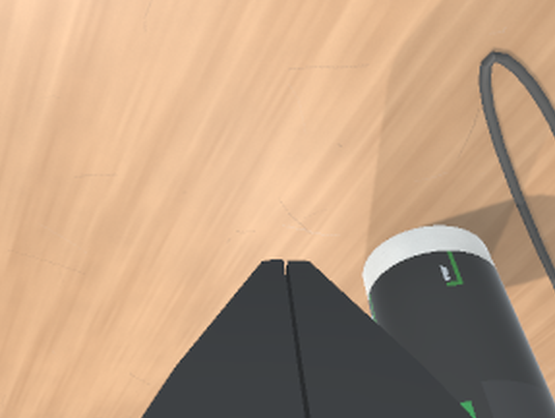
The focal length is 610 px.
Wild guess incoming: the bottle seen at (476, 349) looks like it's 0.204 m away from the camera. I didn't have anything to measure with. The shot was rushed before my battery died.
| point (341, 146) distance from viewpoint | 0.249 m |
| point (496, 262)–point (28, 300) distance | 0.236 m |
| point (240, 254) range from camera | 0.293 m |
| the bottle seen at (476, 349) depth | 0.242 m |
